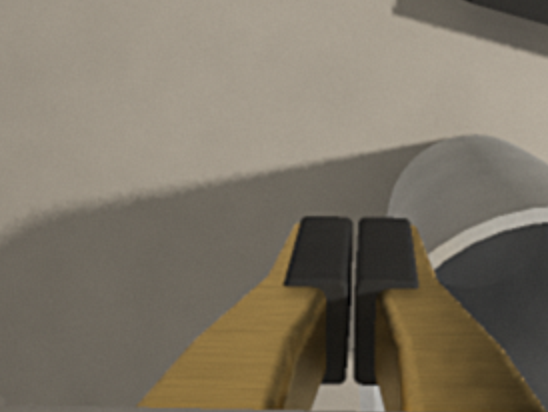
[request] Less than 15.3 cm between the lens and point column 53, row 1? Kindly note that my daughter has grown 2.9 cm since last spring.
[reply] No
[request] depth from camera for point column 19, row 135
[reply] Roughly 24.4 cm
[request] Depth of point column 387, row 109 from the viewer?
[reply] Roughly 23 cm
